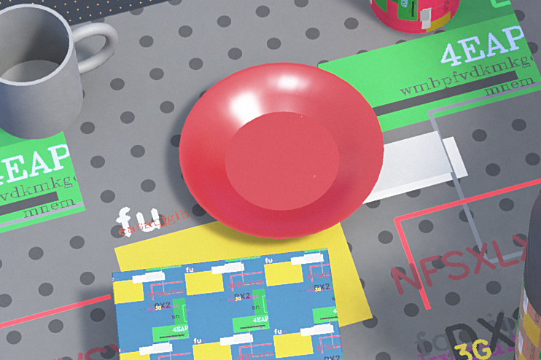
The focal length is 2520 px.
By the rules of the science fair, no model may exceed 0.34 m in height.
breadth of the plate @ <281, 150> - 0.16 m
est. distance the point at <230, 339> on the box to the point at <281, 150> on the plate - 0.2 m
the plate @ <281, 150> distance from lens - 1.97 m
